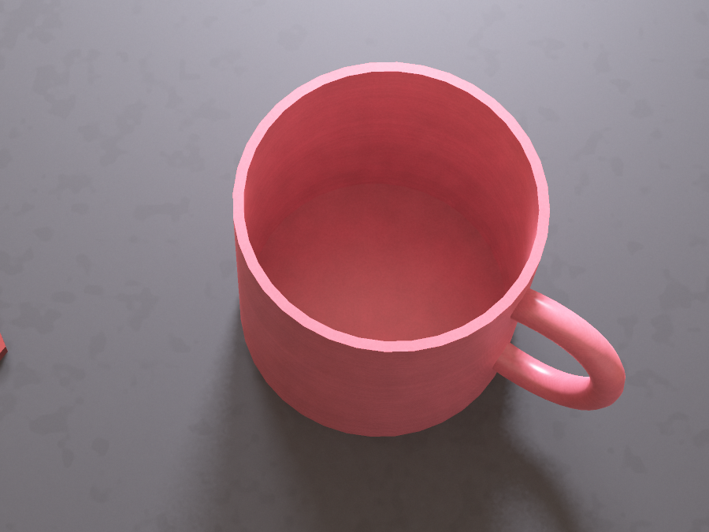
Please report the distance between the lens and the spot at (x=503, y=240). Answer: about 53.3 cm
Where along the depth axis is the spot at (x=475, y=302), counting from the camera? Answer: about 54.4 cm
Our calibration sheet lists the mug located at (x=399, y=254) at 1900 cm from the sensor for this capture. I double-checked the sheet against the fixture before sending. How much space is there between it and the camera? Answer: 1900 cm can't be right. It looks like about 55 cm.
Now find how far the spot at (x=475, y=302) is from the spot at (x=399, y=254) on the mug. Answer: about 2.9 cm
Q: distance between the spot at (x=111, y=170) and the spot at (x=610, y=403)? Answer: about 18.4 cm
